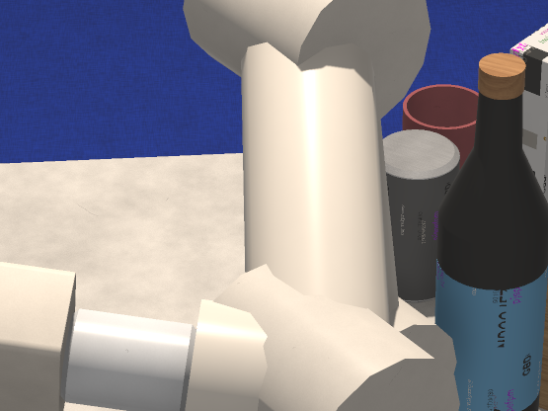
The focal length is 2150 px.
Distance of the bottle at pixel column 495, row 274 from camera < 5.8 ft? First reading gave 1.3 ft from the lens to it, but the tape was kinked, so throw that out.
Yes.
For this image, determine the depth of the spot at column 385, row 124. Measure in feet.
Approximately 10.7 ft.
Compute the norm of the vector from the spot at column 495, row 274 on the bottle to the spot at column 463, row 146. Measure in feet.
Approximately 0.9 ft.
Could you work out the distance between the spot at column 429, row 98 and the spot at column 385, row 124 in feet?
Approximately 5.1 ft.
